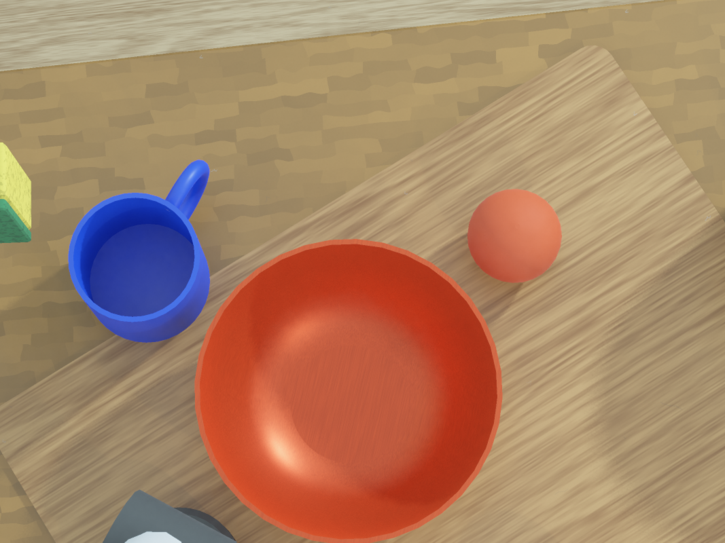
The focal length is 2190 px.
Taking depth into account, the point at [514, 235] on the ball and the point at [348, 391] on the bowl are 0.5 feet apart.
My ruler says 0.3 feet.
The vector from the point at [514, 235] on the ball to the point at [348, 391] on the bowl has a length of 0.3 feet.
